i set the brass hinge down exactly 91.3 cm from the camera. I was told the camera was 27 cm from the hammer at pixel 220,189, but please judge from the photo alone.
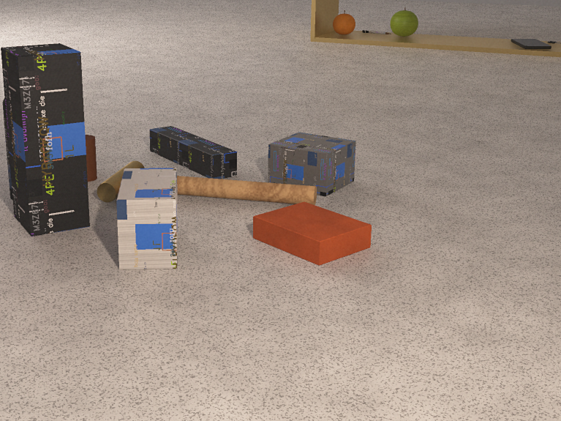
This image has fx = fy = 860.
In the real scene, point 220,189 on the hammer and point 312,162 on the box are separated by 12.8 cm, point to point.
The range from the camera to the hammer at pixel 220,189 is 111.5 cm.
